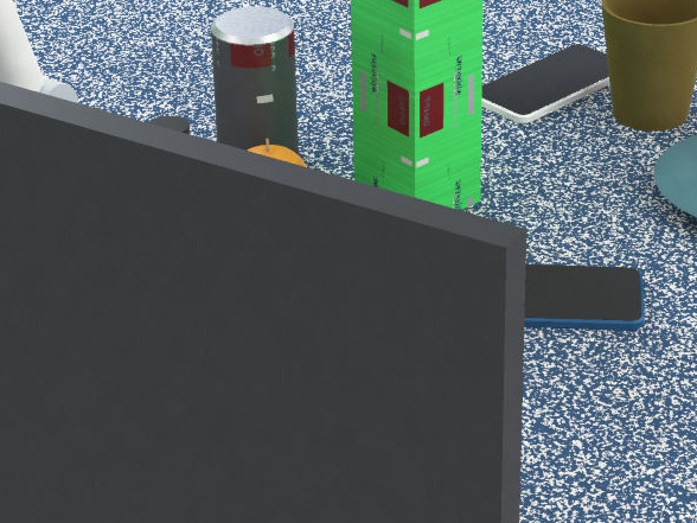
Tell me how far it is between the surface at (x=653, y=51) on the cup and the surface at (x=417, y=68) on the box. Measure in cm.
25.1 centimetres
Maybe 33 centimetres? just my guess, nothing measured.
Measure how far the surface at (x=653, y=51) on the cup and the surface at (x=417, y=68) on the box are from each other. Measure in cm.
25.1 centimetres
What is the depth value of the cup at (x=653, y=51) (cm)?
180.2 centimetres
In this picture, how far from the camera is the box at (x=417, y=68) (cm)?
164.7 centimetres
